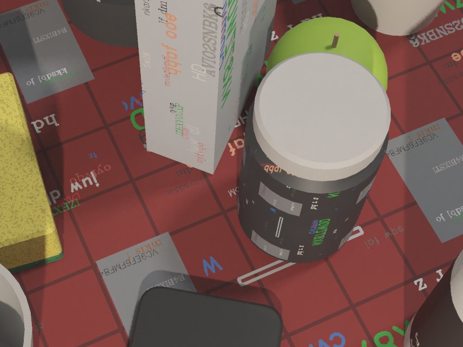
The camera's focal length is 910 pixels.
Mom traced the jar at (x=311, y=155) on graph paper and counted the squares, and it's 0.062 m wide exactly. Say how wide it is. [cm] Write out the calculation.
Actual size = 6.2 cm (as stated)
So the width is 6.2 cm.
